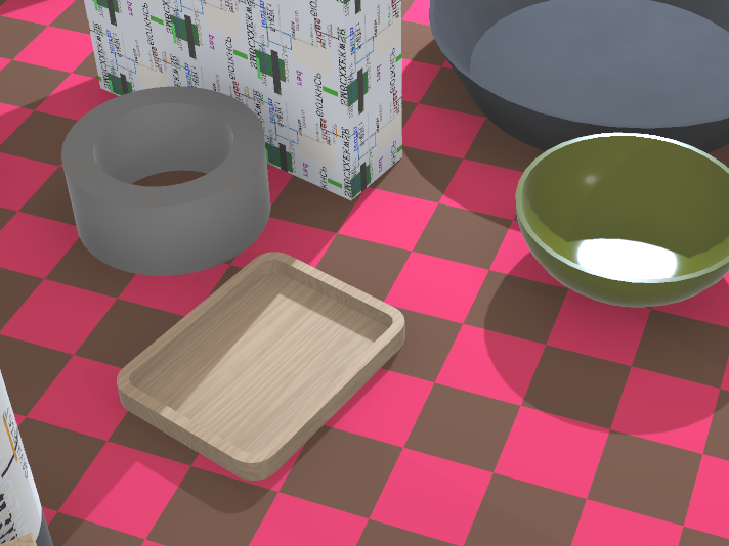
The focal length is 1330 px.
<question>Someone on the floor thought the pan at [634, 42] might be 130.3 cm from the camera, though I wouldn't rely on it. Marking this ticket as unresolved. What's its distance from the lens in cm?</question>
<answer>87.6 cm.</answer>
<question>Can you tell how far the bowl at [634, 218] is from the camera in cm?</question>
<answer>74.1 cm.</answer>
